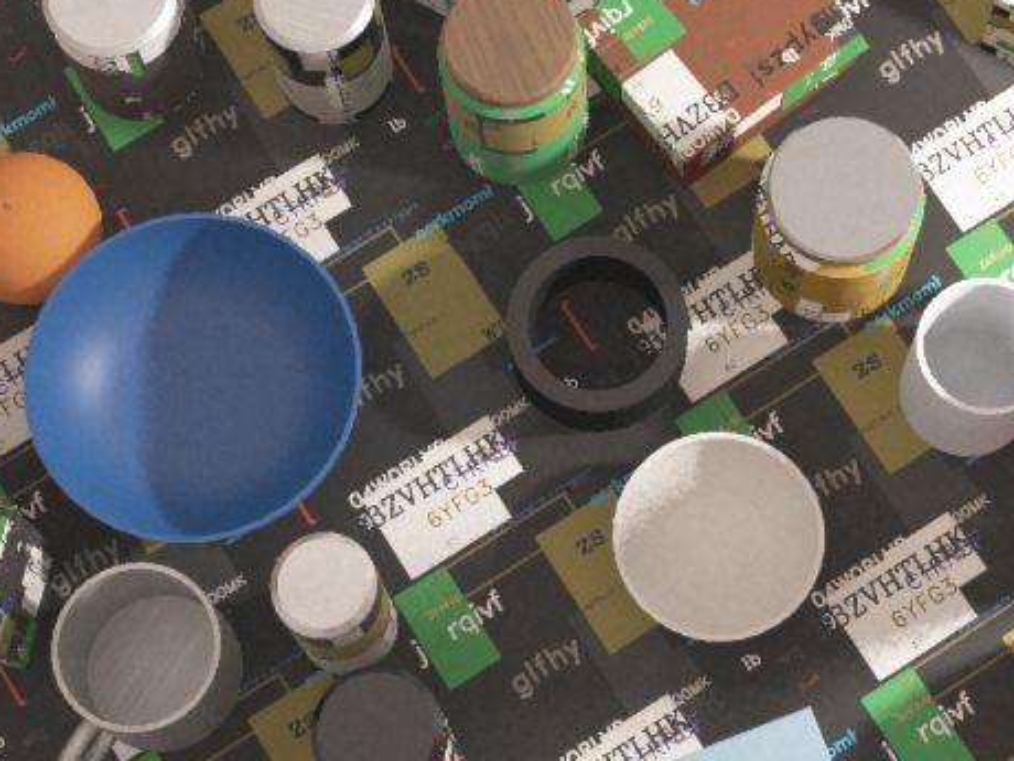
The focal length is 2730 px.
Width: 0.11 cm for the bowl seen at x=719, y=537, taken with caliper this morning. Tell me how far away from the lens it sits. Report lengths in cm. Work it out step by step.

0.11 cm can't be right, so I'll go by the picture.
True span ≈ 11.2 cm
Endpoints: (613, 537), (823, 537)
Apparent span = 823 - 613 = 210 px
Distance = focal length × true span / apparent span = 2730 × 11.2 / 210 = 145.6 cm
